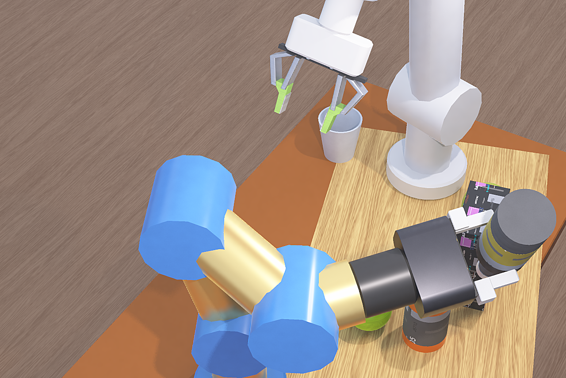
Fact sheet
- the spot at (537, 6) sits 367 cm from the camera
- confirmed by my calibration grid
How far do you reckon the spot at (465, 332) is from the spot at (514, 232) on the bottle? 46 cm
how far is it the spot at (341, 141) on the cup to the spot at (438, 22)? 33 cm
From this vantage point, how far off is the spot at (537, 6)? 367 cm
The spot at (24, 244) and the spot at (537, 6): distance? 211 cm
